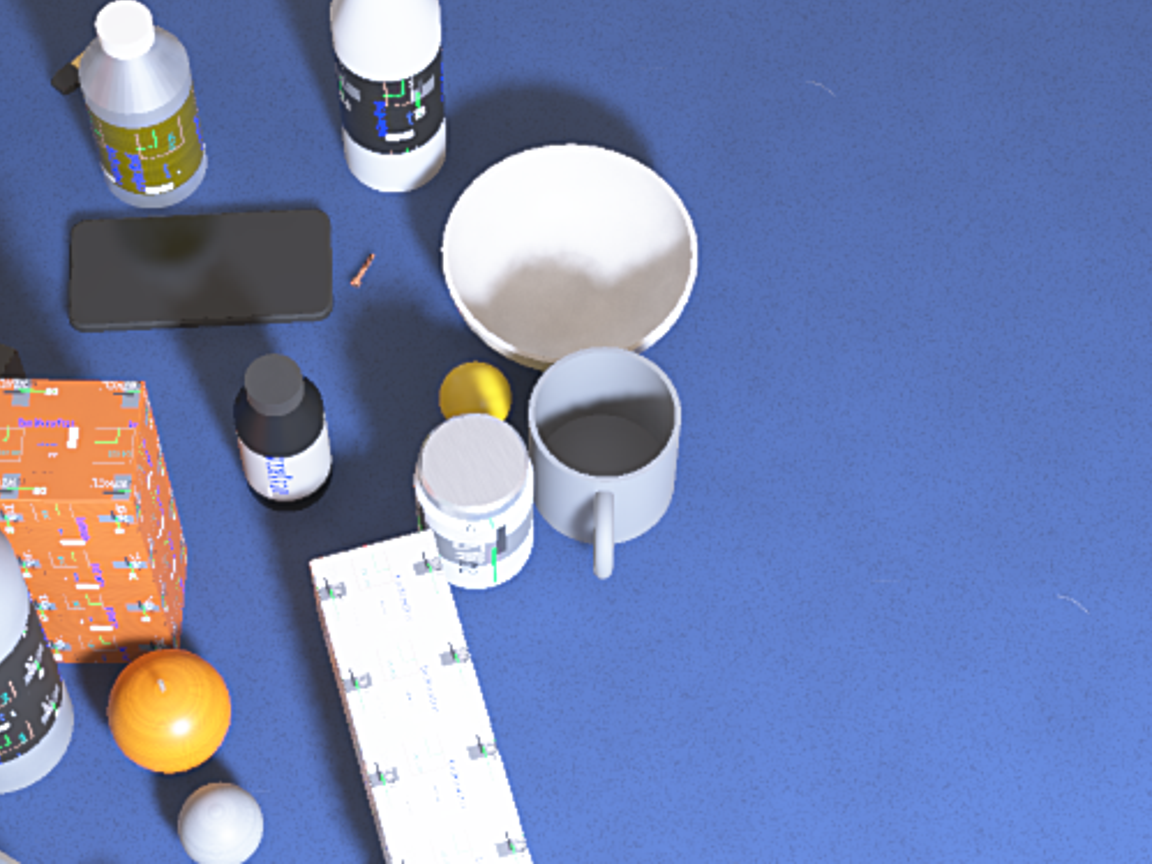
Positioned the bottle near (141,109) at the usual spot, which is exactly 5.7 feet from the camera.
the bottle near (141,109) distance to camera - 5.7 feet.
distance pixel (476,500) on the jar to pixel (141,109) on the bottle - 1.1 feet.
